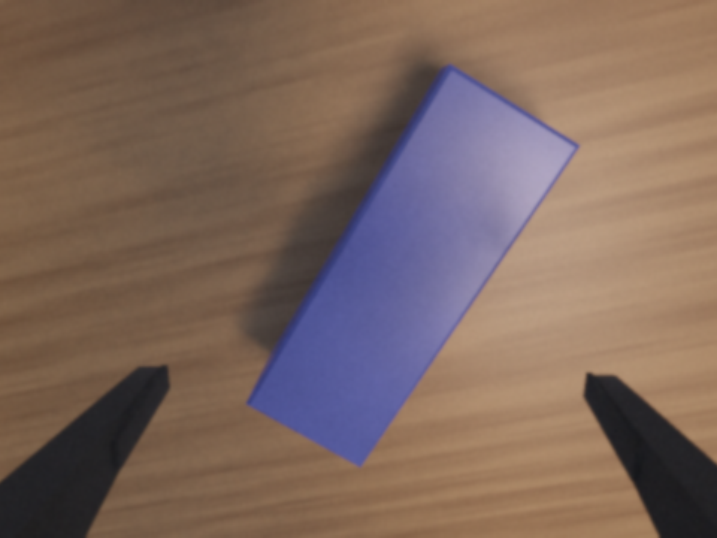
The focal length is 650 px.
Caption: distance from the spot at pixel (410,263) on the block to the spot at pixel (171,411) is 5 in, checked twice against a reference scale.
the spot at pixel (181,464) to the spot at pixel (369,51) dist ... 7 in
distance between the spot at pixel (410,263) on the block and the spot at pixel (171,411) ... 5 in
